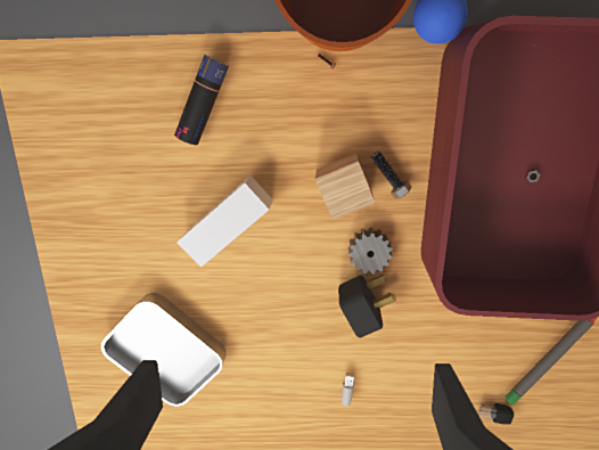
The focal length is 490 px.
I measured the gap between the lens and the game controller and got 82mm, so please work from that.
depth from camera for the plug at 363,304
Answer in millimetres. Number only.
417
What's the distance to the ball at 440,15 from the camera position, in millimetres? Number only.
348
